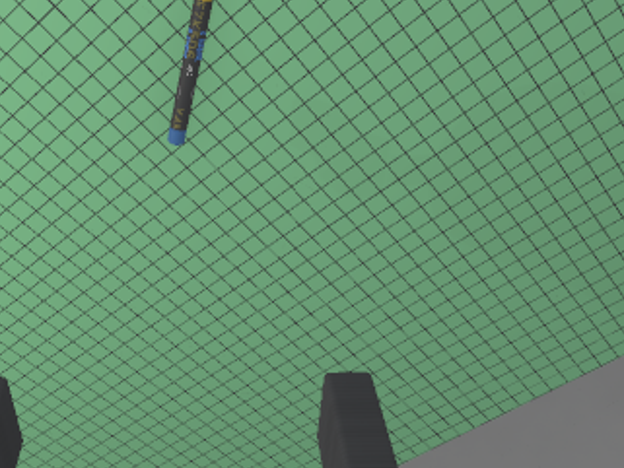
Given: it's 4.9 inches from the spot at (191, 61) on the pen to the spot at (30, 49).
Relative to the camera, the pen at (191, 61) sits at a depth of 18.2 inches.
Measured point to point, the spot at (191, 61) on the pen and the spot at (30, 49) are 4.9 inches apart.
